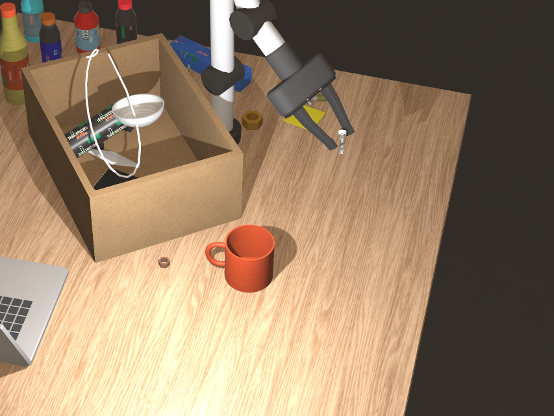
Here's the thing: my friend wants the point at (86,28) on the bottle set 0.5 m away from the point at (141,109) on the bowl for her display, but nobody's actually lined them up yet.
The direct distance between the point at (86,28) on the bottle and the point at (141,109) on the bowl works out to 0.4 m.
